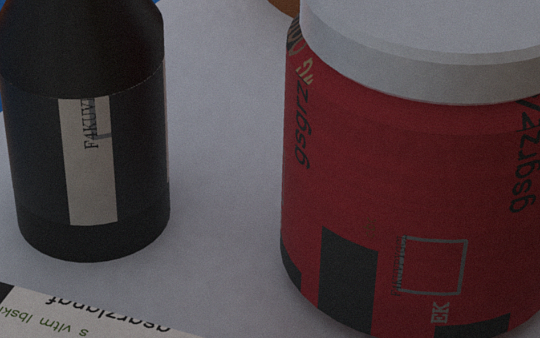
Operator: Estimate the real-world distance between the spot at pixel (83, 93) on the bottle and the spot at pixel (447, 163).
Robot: Somewhere around 104 mm.
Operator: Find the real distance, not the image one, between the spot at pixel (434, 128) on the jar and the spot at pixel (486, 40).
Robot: I'd say 25 mm.
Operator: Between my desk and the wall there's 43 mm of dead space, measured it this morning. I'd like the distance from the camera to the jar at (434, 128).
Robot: It's about 296 mm away.
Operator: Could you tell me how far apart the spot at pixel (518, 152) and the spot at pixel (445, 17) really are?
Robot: Around 38 mm.
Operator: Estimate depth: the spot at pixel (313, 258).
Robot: I'd estimate 342 mm.
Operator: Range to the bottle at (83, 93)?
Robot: That's 336 mm.
